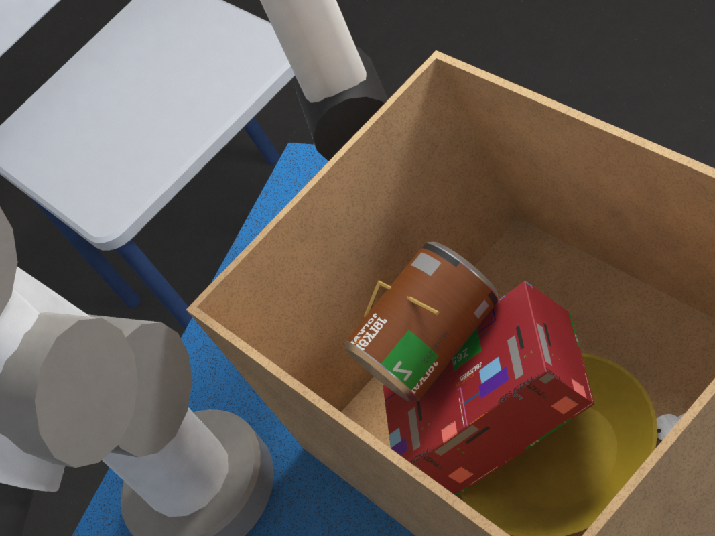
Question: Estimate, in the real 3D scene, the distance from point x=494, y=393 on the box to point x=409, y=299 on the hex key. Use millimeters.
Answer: Roughly 97 millimeters in a straight line.

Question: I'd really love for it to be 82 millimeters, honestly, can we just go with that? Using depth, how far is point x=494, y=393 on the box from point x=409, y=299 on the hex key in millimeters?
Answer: Around 97 millimeters.

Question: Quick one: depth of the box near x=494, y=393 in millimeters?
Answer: About 1078 millimeters.

